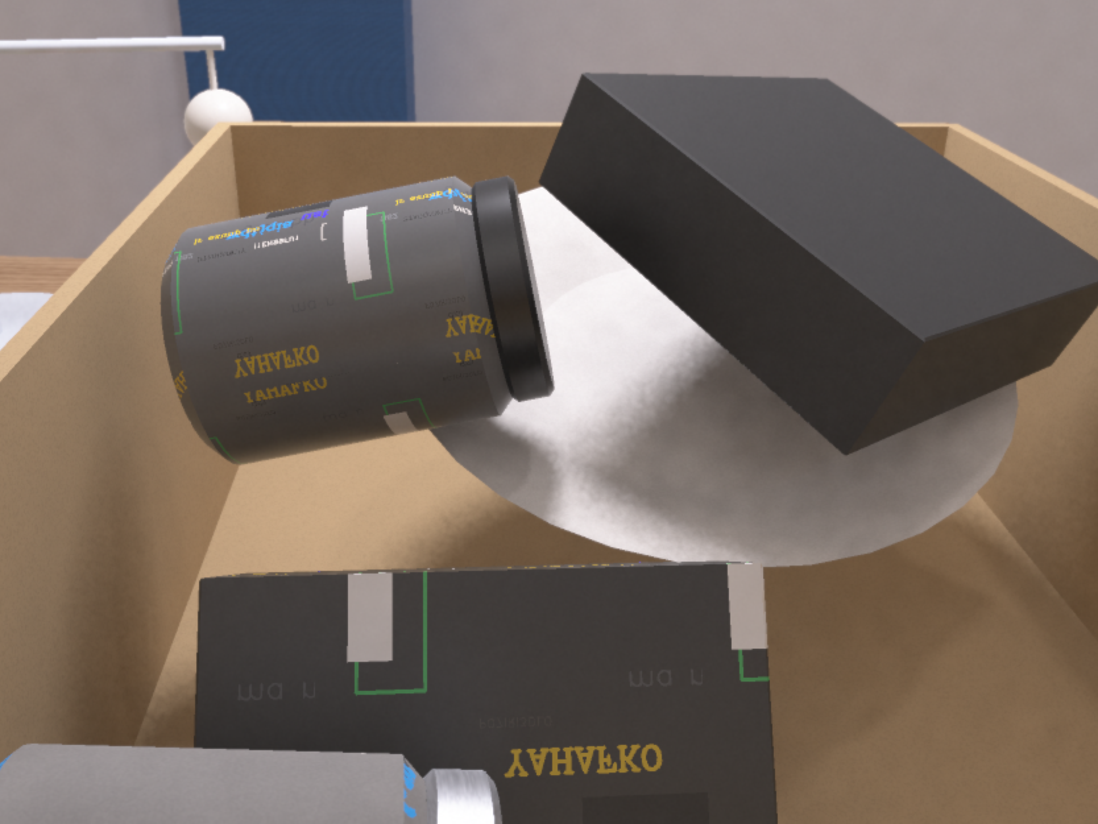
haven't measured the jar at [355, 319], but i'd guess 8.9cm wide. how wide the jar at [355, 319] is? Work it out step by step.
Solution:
Distance ≈ 36.1 cm
Edges: (328, 200), (375, 438)
Apparent size = √((375 − 328)² + (438 − 200)²) = 243 px
Focal length ≈ 1080 px
Physical size = distance × apparent size ÷ focal length = 36.1 × 243 ÷ 1080 = 8.1 cm
